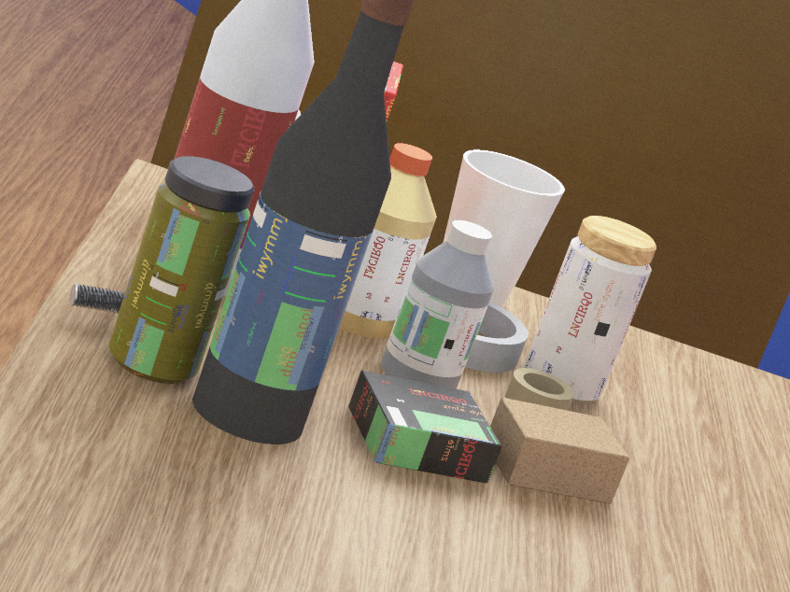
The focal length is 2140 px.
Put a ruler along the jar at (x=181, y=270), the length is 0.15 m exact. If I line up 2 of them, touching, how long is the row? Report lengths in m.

That would be 0.3 m.

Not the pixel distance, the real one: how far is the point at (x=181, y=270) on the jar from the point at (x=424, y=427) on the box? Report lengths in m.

0.19 m

